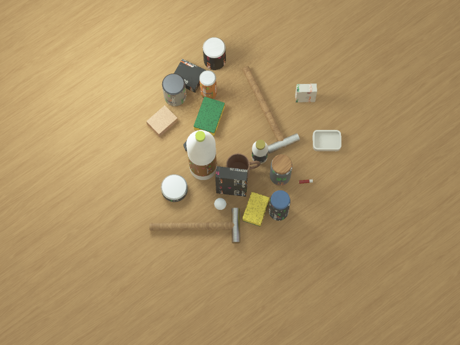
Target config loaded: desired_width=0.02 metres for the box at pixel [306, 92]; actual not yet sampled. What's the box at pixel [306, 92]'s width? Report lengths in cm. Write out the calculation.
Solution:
Depth ≈ 339.0 cm
Edges: (295, 93), (316, 92)
Size in the image = √((316 - 295)² + (93 - 92)²) = 21 px
Focal length ≈ 1050 px
True size = depth × size in the image / focal length = 339.0 × 21 / 1050 = 6.8 cm
